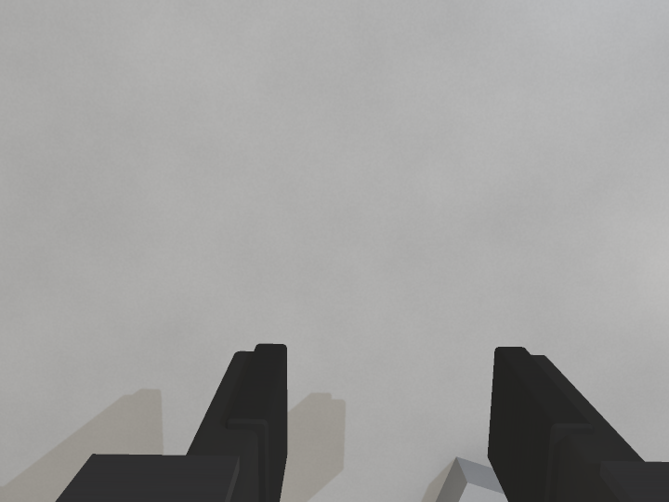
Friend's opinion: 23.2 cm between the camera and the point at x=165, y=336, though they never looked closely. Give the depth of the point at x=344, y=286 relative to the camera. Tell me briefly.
17.5 cm, roughly.
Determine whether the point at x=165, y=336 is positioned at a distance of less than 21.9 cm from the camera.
yep
